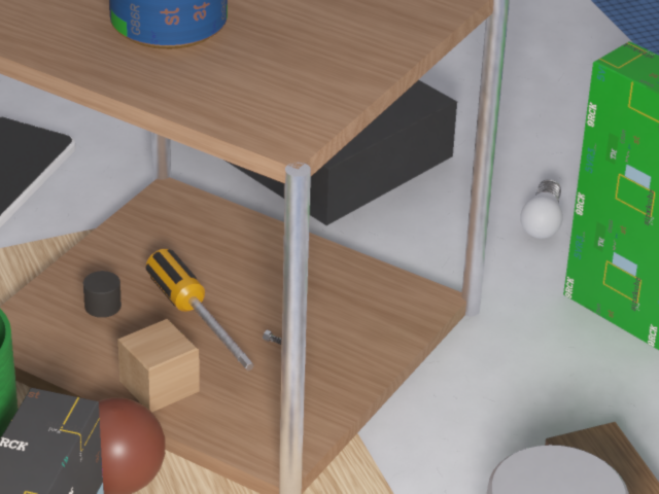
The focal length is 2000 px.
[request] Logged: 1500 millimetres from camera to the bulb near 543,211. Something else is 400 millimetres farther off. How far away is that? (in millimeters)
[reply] 1900
